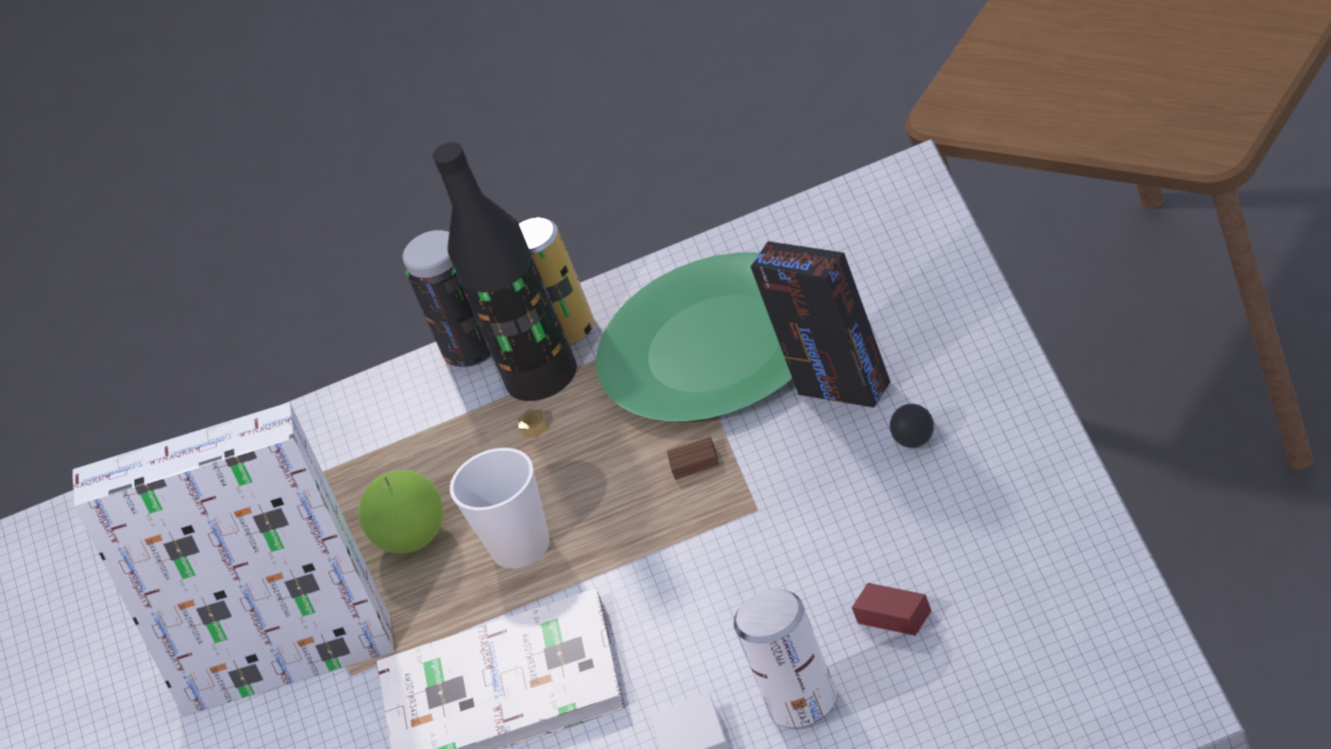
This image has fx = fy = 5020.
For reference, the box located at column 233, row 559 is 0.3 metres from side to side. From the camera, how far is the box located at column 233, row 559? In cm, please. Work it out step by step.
Actual span ≈ 30.0 cm (as stated)
Edge pixels: (128, 609), (340, 510)
Apparent span = √((340 - 128)² + (609 - 510)²) = 234 px
Distance = focal length × actual span / apparent span = 5020 × 30.0 / 234 = 643.6 cm
